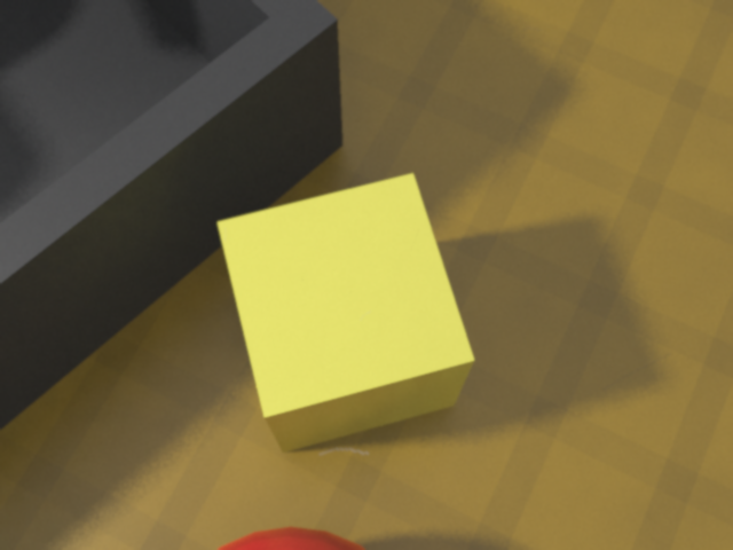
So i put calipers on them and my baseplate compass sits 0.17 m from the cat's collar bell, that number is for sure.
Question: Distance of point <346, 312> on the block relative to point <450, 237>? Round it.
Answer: Roughly 0.08 m in a straight line.

